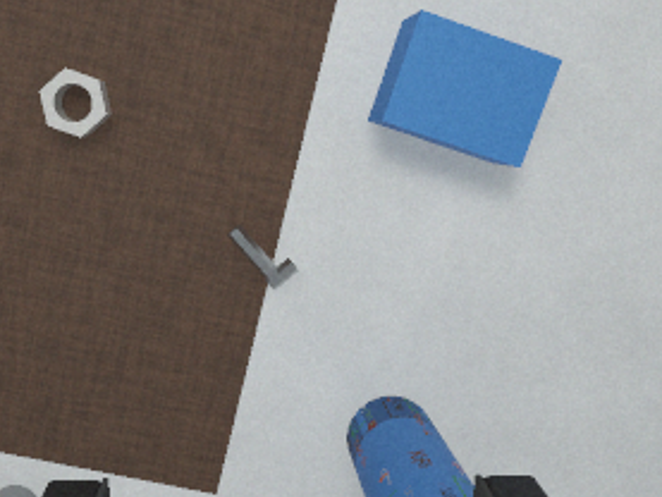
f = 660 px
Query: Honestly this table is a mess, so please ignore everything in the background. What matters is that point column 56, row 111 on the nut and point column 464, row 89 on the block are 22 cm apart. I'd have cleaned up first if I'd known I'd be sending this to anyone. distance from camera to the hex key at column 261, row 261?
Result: 38.8 cm
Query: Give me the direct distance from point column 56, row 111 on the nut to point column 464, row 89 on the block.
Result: 22 cm
